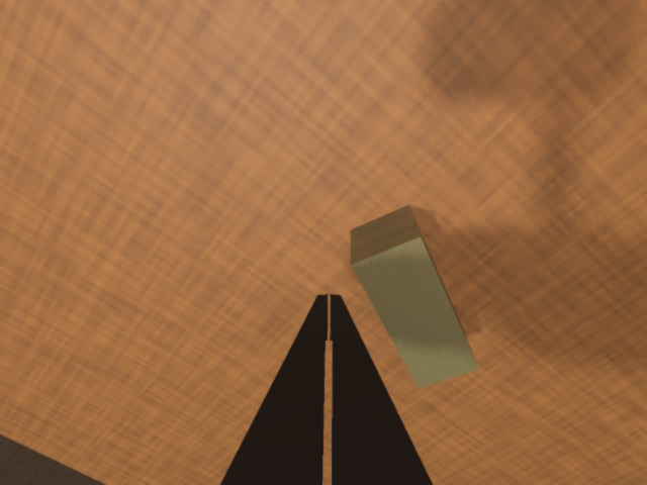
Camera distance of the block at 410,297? 18.3 cm, roughly.
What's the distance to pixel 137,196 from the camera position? Estimated at 20.8 cm.
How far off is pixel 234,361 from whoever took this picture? 25.7 cm, roughly.
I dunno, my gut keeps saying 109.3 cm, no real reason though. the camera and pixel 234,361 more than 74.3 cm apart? no
